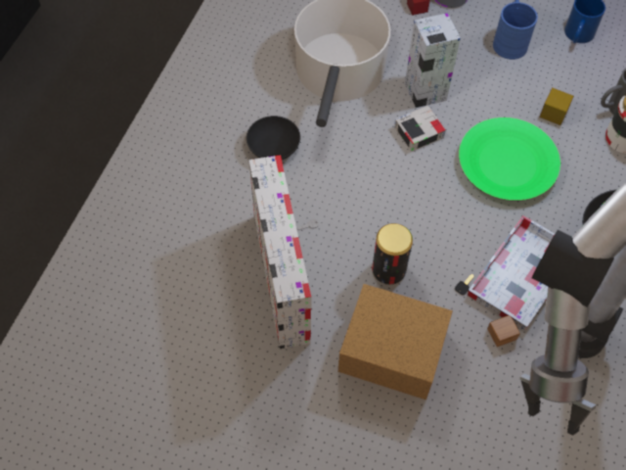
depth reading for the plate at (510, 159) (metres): 1.79
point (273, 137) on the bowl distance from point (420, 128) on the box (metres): 0.3
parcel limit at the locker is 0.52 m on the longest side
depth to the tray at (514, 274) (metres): 1.66
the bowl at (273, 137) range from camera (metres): 1.81
